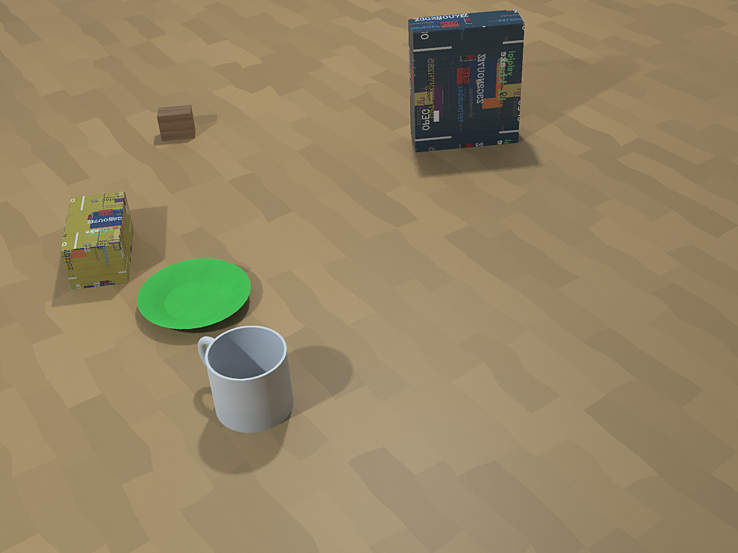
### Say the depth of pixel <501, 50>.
The camera is 1462 millimeters from pixel <501, 50>.

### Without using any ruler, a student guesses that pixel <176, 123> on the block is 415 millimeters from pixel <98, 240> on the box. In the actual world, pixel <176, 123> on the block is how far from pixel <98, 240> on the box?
387 millimeters

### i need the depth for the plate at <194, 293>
Roughly 1282 millimeters from the viewpoint.

